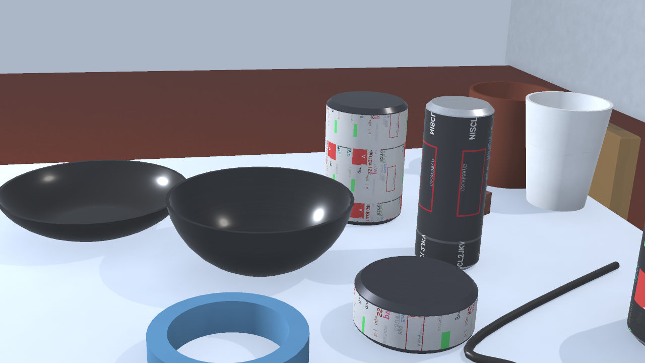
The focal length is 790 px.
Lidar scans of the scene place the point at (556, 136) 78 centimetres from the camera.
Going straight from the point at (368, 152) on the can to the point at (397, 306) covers 22.4 centimetres.
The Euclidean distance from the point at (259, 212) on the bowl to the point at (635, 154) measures 151.5 centimetres.
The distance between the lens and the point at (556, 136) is 78 centimetres.
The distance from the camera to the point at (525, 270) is 67.6 centimetres.
